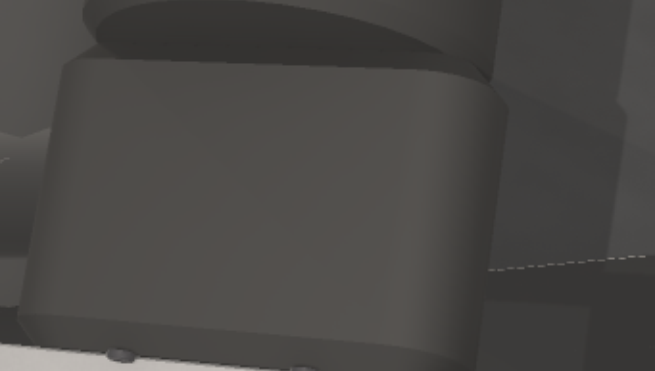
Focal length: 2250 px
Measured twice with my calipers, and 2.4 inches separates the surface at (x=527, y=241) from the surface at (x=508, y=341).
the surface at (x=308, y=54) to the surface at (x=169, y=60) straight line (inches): 0.9
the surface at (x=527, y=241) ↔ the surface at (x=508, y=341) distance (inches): 2.4
